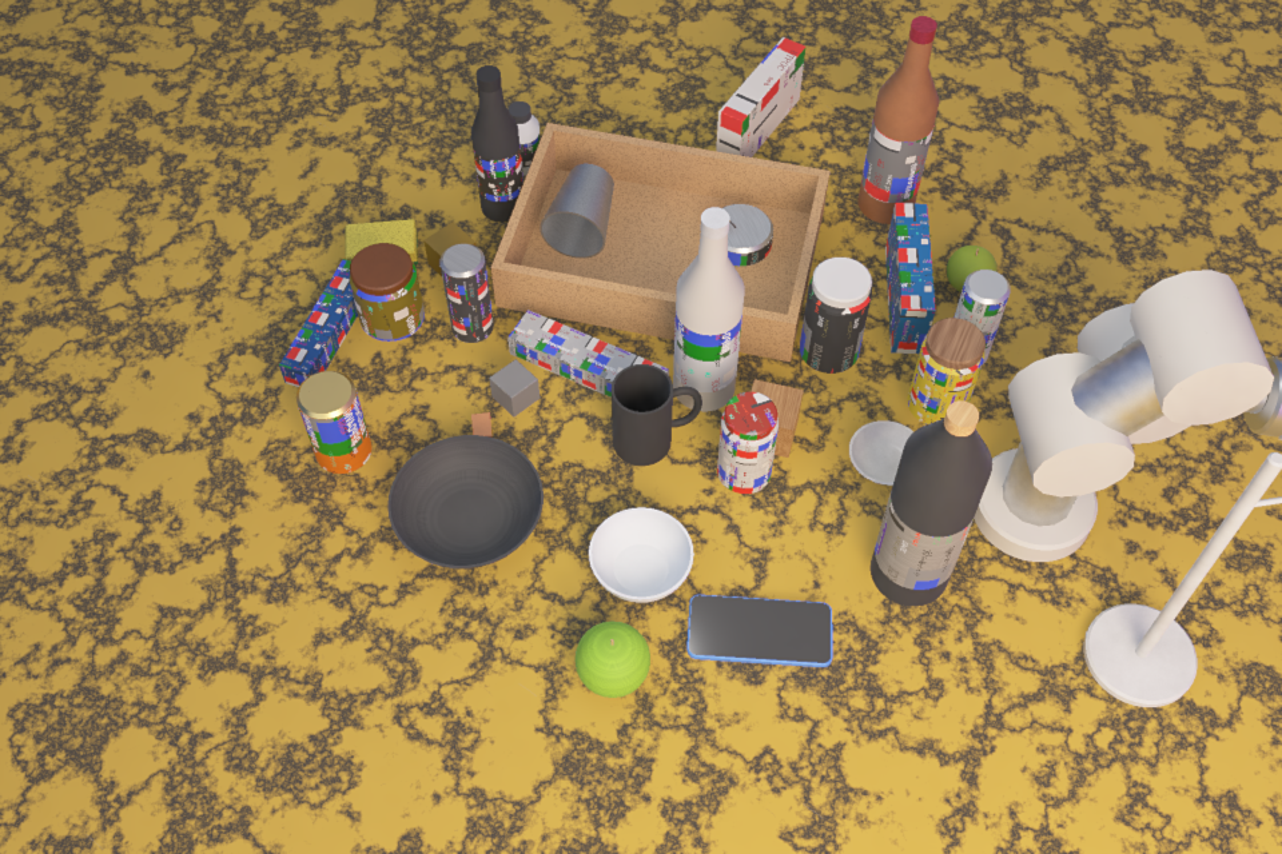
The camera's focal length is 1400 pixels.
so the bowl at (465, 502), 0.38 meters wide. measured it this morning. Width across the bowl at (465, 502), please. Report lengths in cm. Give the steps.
Real size = 38.0 cm (from the question)
No estimate is needed, so the answer is 38.0 cm.
